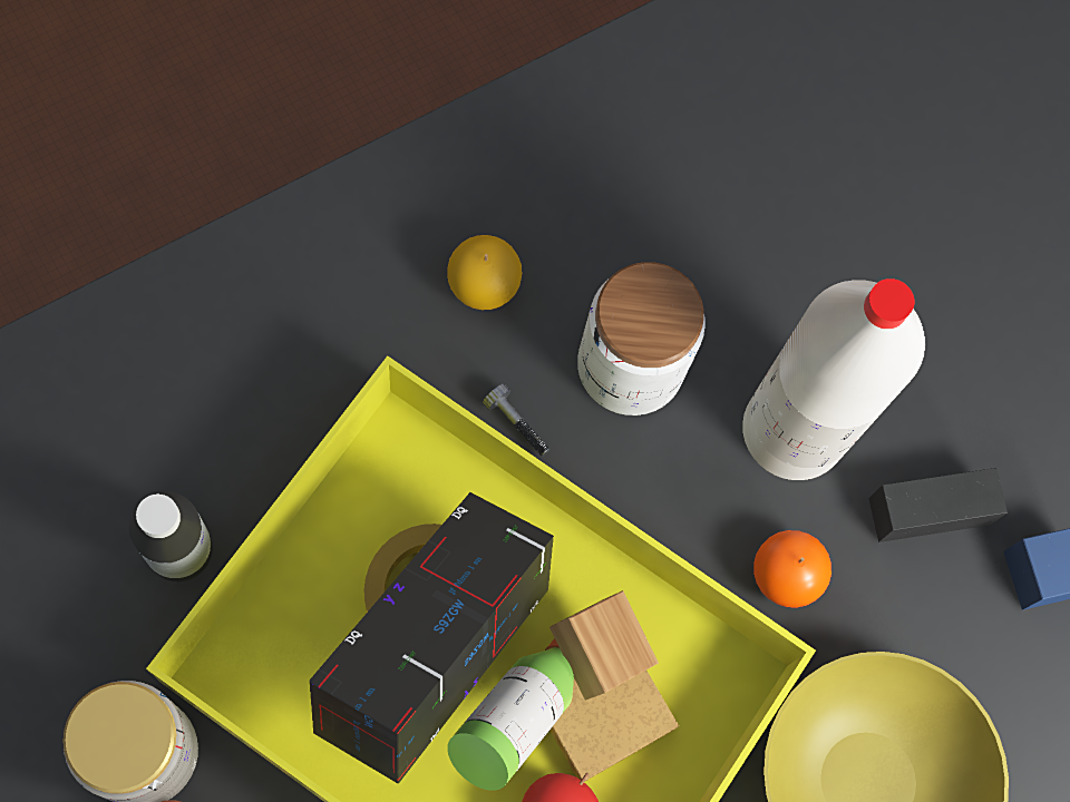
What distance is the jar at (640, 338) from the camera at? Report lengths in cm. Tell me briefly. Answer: Estimated at 132 cm.
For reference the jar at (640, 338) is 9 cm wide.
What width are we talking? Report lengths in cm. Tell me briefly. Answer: 9 cm, going by the figure you gave.
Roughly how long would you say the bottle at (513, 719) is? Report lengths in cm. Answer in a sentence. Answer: It's 12 cm long.
